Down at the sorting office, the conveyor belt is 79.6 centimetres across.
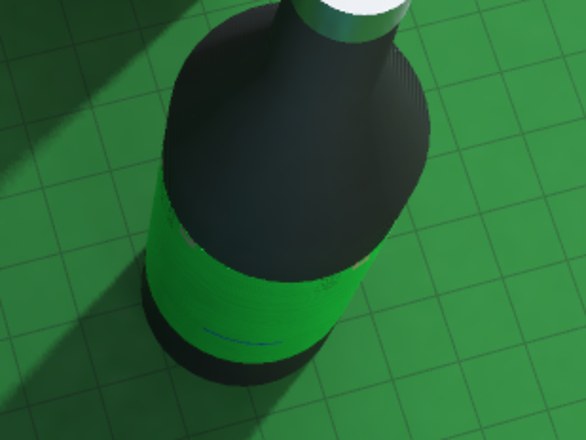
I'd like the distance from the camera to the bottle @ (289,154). approximately 51.6 centimetres
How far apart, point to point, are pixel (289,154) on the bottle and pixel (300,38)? approximately 5.4 centimetres
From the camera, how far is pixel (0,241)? approximately 72.7 centimetres
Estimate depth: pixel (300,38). approximately 46.9 centimetres
